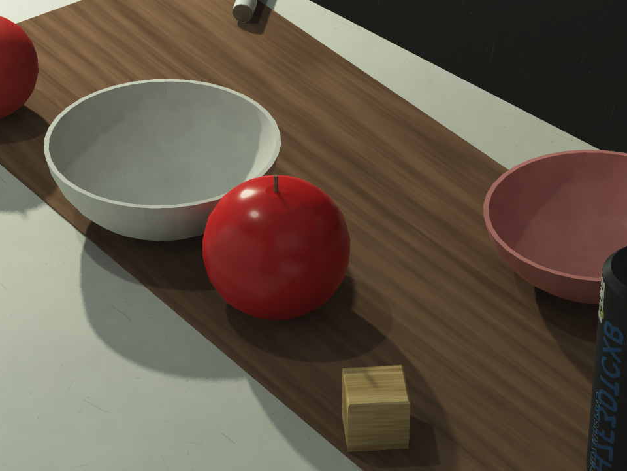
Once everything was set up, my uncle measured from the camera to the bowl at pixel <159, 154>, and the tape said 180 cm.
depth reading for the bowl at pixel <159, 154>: 180 cm.
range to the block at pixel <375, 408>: 154 cm.
